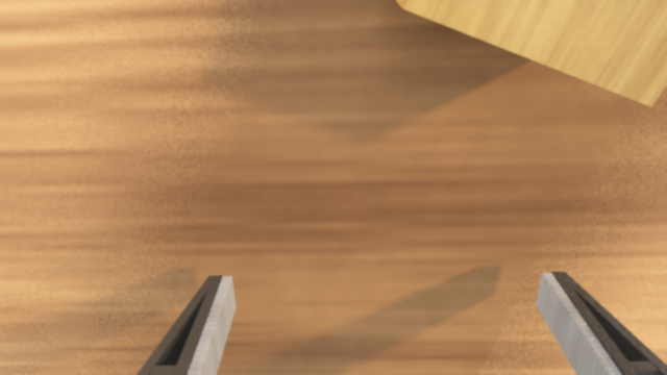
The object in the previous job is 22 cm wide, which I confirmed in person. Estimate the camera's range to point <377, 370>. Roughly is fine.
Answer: 14 cm
